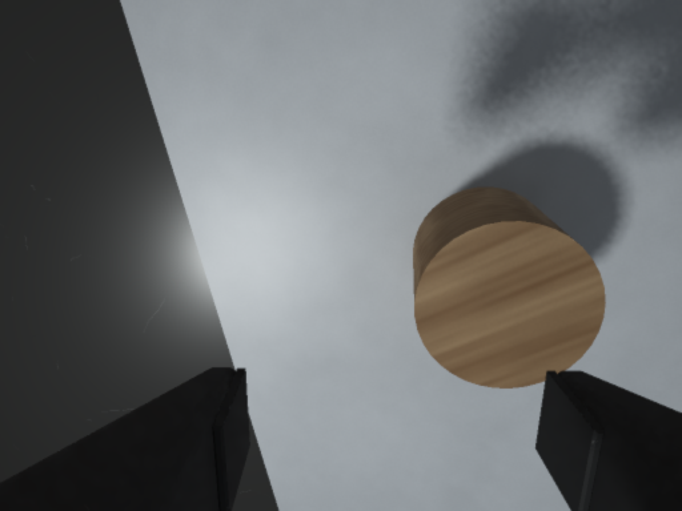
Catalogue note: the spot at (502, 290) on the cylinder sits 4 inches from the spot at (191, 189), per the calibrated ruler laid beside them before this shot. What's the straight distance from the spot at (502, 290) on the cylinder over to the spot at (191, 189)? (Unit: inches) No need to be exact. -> 4 inches
